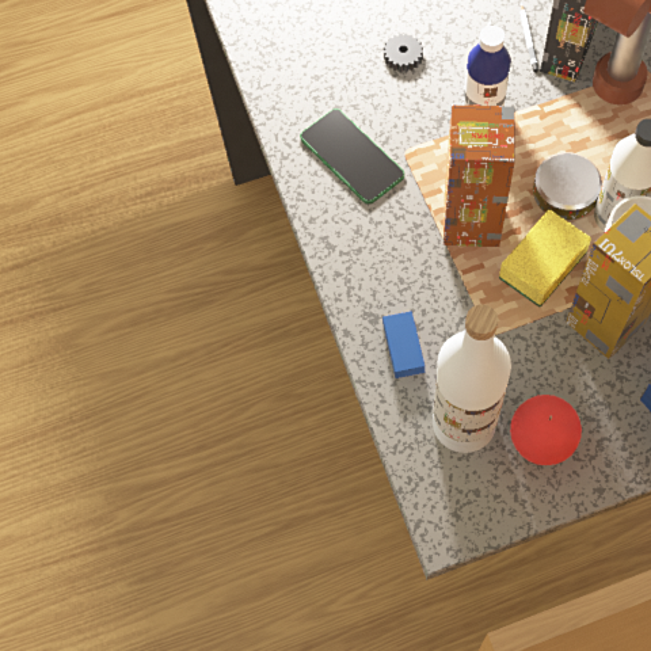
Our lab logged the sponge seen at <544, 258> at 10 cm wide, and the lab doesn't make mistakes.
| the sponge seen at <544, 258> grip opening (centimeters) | 10 |
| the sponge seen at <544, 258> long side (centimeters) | 15 |
